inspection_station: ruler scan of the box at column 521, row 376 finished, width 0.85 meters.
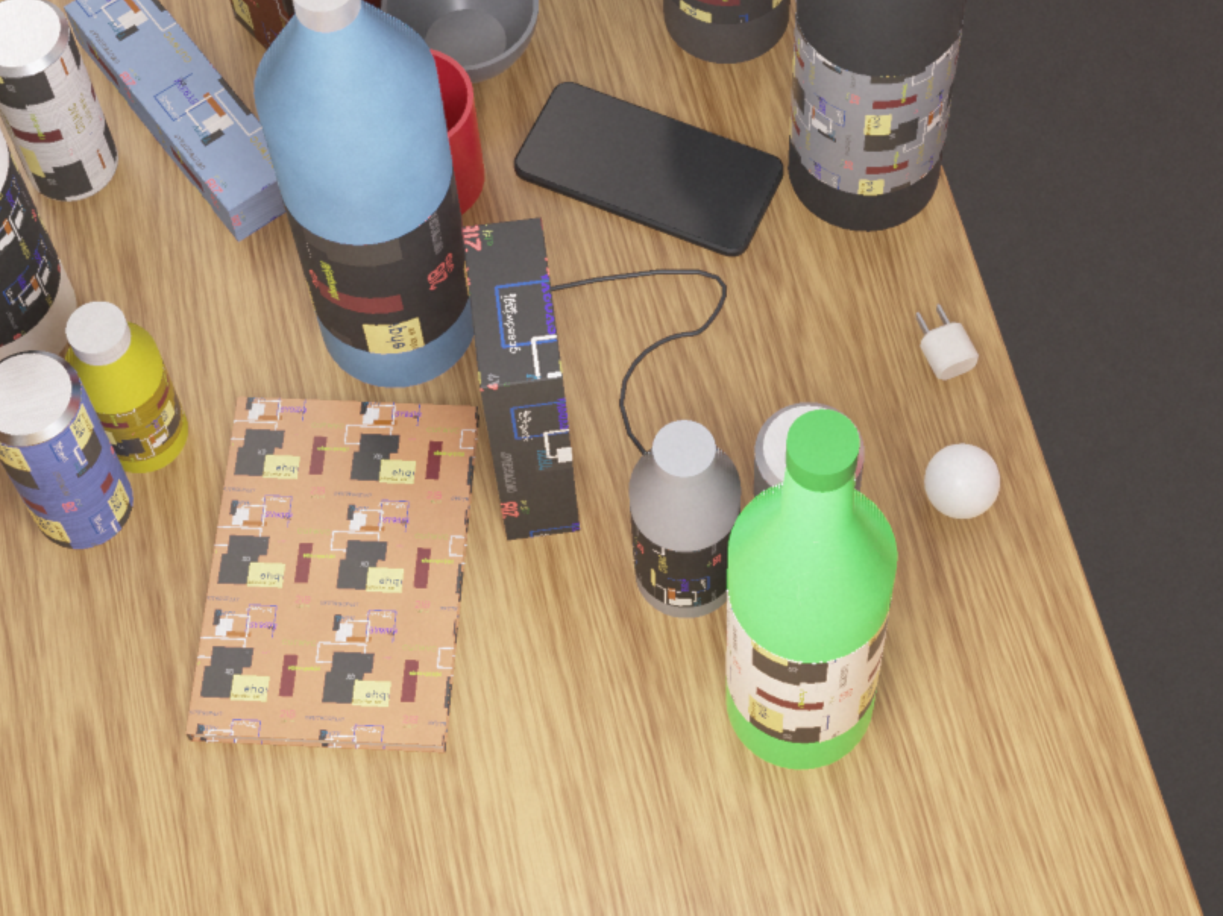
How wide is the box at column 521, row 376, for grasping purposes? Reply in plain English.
Roughly 0.039 meters. The 0.85 meters figure must have the wrong number or unit.

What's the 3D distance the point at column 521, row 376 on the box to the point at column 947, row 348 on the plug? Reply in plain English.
Just about 0.288 meters.

